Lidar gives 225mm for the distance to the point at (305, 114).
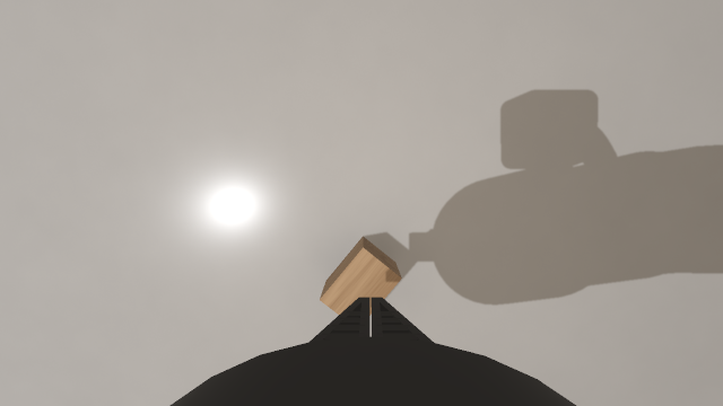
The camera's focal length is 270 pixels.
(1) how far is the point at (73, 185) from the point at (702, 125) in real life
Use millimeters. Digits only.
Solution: 529
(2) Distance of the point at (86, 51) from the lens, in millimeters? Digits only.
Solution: 220
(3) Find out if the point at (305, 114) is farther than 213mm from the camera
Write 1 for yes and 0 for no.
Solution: 1
